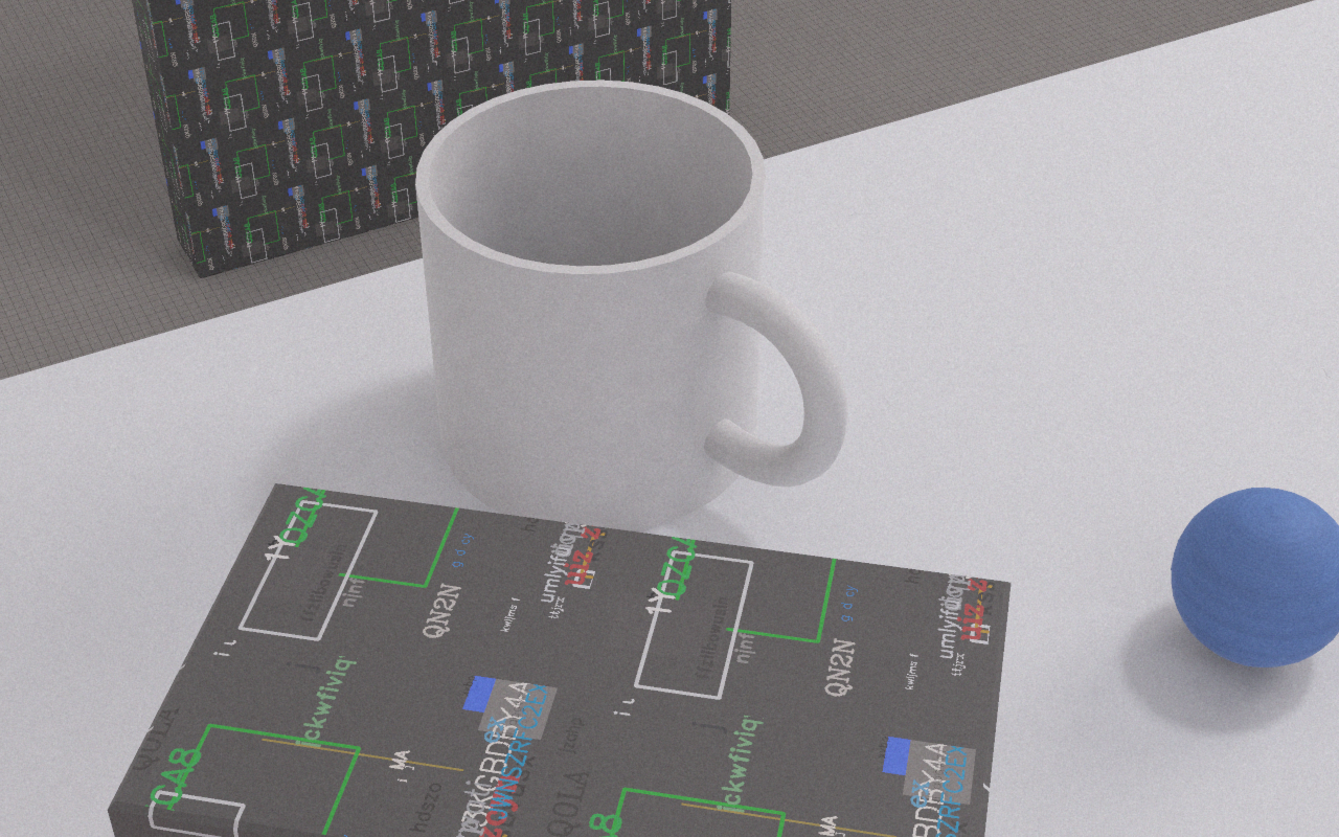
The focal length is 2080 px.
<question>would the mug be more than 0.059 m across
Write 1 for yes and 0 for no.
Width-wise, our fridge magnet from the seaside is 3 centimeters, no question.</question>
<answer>1</answer>
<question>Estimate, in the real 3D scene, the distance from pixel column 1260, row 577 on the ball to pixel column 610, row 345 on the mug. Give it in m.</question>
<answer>0.149 m</answer>
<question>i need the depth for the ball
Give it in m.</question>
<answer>0.442 m</answer>
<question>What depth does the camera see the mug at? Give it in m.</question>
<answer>0.465 m</answer>
